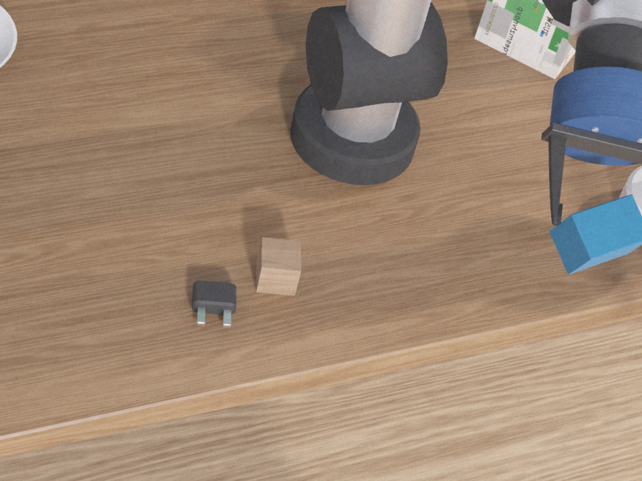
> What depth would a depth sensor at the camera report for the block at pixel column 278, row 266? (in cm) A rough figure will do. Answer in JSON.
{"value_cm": 127}
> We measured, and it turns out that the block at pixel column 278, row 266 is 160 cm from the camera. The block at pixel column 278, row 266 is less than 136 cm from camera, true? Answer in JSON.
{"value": false}
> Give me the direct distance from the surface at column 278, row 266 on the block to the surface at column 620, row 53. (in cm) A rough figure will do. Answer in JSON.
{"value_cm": 46}
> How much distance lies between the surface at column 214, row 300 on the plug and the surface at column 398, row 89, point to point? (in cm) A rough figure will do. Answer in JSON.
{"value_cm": 32}
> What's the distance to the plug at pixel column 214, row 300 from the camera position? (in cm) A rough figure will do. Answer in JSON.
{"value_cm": 158}
